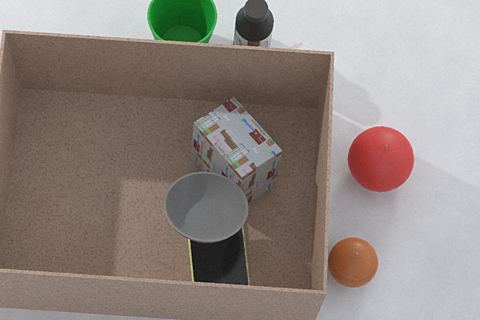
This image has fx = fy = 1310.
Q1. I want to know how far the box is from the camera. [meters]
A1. 1.59 metres

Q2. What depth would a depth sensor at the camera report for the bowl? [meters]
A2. 1.61 metres

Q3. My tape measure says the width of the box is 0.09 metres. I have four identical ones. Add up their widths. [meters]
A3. 0.36 metres

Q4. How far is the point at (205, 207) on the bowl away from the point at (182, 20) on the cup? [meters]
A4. 0.3 metres

